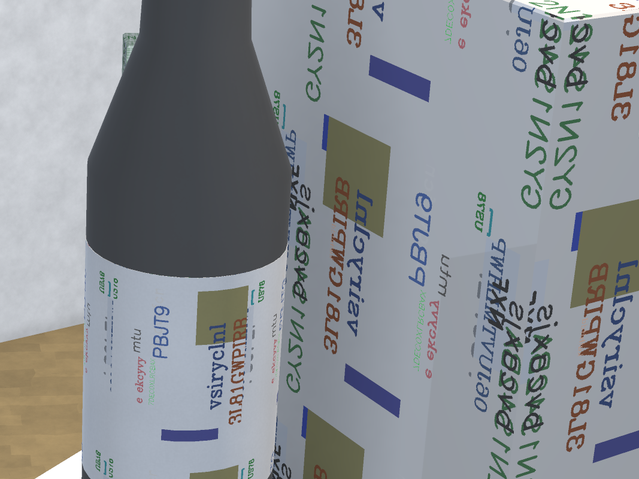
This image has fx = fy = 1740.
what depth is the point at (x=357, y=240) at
53.2 cm
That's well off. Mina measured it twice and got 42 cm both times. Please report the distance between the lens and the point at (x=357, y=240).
42 cm
